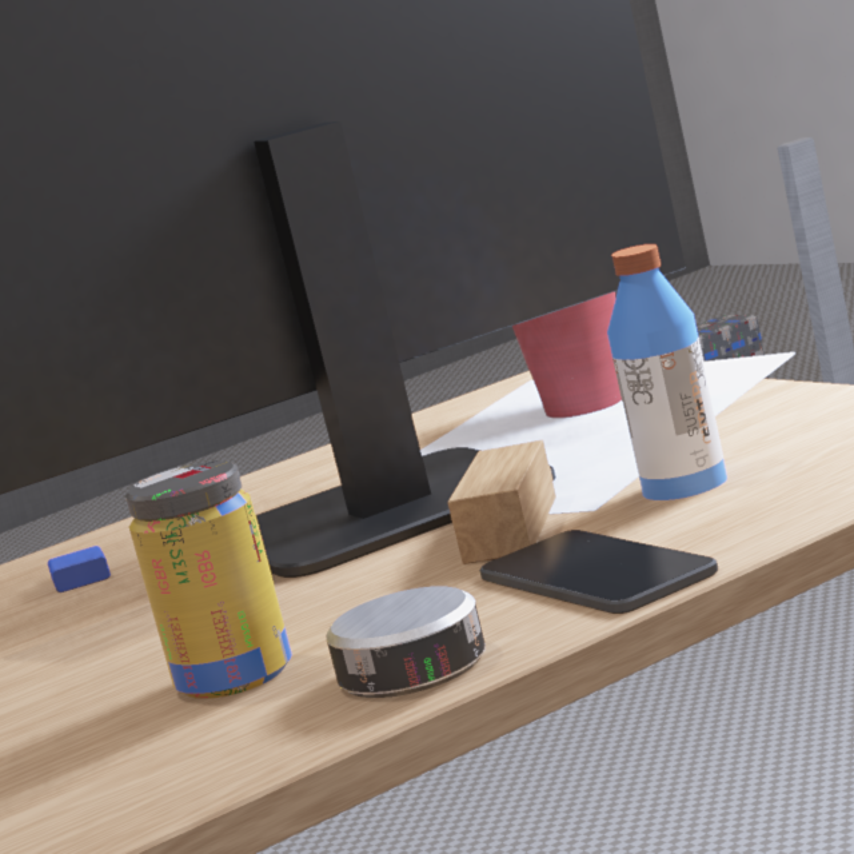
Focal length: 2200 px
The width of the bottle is 56 mm.
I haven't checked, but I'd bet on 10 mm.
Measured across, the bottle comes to 56 mm.
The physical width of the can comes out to 82 mm.
